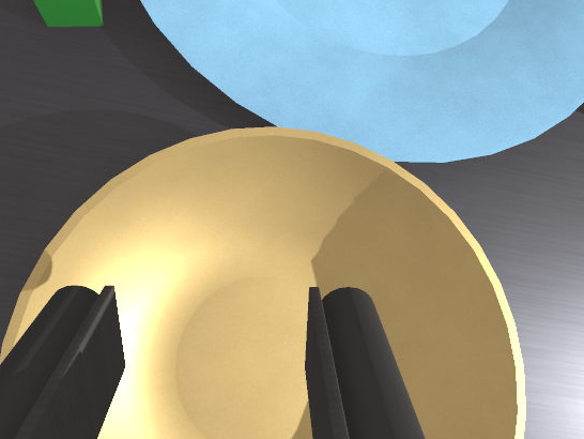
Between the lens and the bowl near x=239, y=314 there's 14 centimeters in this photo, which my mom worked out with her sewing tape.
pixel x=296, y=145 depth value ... 12 centimeters
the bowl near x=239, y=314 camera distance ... 14 centimeters
